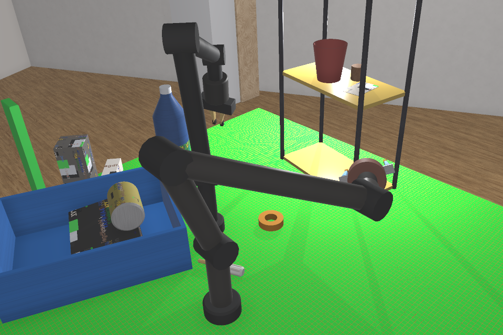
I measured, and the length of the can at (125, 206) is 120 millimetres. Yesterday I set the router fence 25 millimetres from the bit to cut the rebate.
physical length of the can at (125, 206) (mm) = 120
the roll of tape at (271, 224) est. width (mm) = 61
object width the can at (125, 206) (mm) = 71
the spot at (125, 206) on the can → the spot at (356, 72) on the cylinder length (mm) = 661
